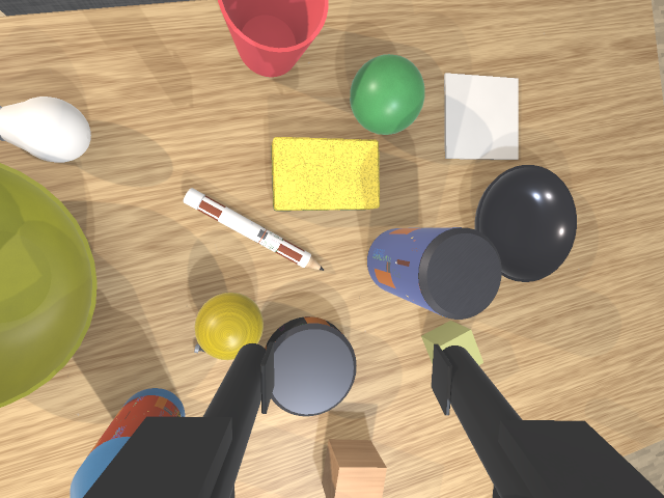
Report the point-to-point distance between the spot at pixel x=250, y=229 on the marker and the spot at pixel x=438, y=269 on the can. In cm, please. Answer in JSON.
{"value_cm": 17}
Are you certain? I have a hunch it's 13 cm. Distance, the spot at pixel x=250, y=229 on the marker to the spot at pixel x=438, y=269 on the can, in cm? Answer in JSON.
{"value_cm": 17}
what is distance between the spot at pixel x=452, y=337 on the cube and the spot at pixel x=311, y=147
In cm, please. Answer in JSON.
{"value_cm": 22}
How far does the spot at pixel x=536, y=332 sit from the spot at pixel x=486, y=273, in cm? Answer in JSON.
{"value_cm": 22}
